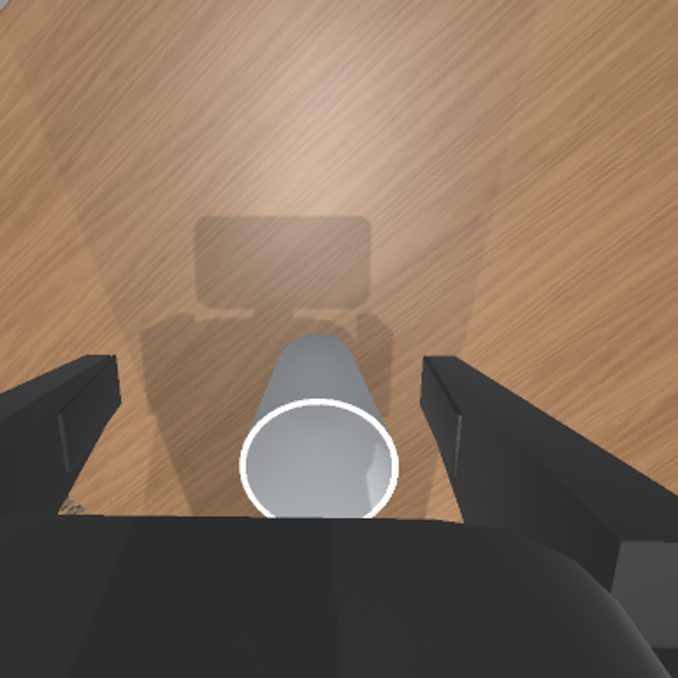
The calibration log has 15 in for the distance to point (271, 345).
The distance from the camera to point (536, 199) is 13.8 in.
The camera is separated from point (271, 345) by 15 in.
